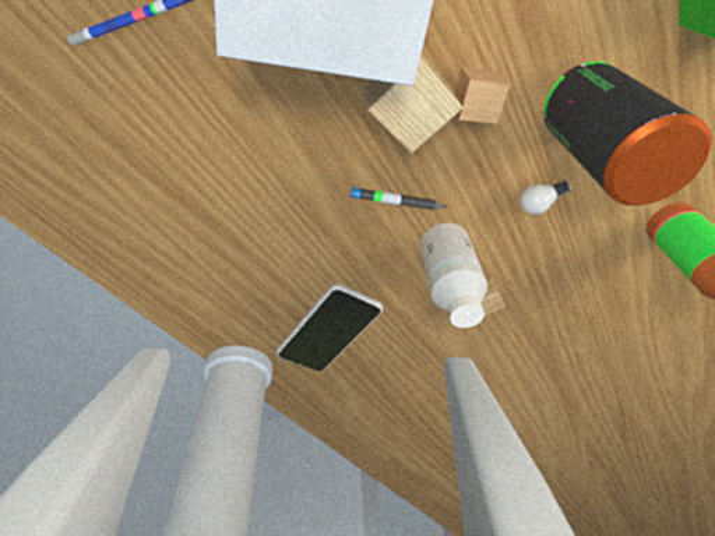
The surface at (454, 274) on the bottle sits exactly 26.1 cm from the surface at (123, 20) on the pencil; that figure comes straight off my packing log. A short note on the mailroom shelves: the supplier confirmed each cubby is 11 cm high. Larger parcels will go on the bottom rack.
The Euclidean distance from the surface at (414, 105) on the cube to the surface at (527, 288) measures 23.4 cm.
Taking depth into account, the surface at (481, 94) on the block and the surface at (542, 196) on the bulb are 9.9 cm apart.
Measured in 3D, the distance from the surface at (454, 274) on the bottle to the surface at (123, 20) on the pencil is 26.1 cm.
